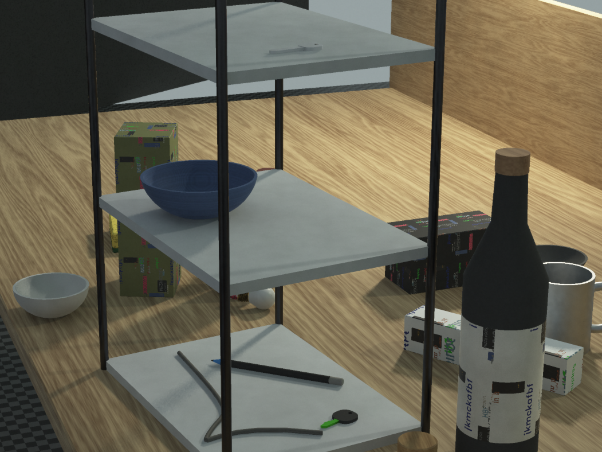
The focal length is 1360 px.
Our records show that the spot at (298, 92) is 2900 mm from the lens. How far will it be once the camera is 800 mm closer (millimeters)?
2100 mm.
